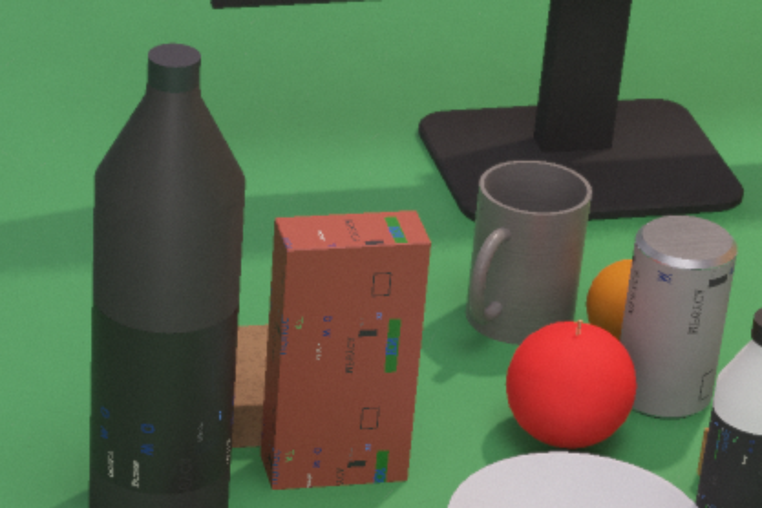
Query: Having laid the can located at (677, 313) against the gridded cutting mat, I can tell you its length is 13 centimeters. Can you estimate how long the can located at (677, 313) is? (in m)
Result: 0.13 meters
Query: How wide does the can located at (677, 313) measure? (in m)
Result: 0.06 meters
